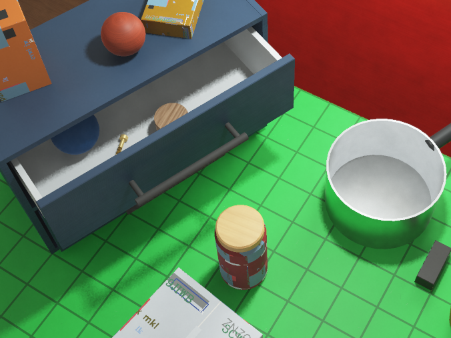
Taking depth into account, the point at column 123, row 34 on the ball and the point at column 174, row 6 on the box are 92 mm apart.
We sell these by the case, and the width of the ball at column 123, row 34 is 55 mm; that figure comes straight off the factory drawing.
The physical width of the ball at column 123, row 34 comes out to 55 mm.
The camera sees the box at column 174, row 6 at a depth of 991 mm.
